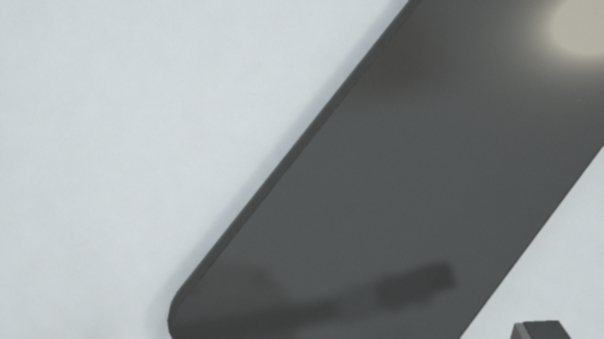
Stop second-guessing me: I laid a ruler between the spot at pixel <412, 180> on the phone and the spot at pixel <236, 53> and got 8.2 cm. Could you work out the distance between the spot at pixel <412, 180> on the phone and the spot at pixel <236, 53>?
8.2 cm, as you mentioned.

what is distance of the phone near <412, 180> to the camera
18.5 cm from the camera.

